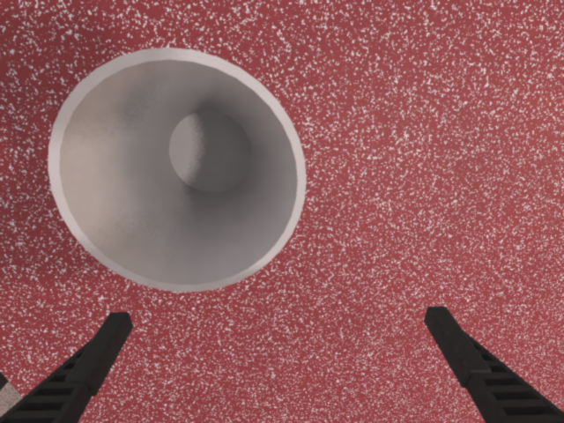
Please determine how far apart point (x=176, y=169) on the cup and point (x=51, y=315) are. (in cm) Going straight from point (x=176, y=169) on the cup to point (x=51, y=315) covers 13.6 cm.
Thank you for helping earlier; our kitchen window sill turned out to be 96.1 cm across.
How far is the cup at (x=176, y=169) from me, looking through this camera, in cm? The cup at (x=176, y=169) is at a depth of 17.3 cm.
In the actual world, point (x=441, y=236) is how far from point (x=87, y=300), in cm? As the crow flies, point (x=441, y=236) to point (x=87, y=300) is 25.9 cm.
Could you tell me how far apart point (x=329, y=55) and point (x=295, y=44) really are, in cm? In the real scene, point (x=329, y=55) and point (x=295, y=44) are separated by 2.1 cm, point to point.
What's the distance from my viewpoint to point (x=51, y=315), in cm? Point (x=51, y=315) is at a depth of 19.6 cm.
